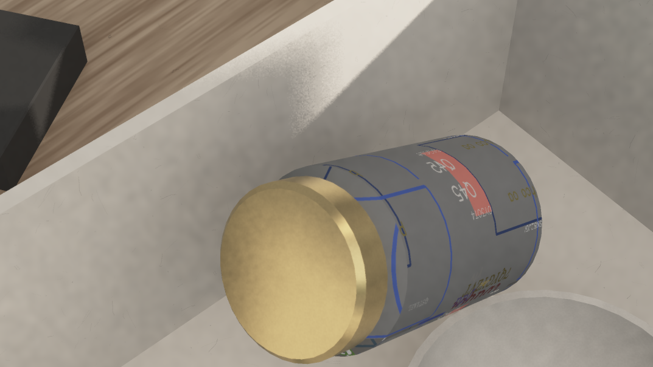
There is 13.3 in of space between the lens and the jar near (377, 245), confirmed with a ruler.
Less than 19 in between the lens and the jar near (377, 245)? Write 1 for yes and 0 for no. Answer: 1
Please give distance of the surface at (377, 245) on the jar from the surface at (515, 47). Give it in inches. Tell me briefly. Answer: It comes to 7 in.
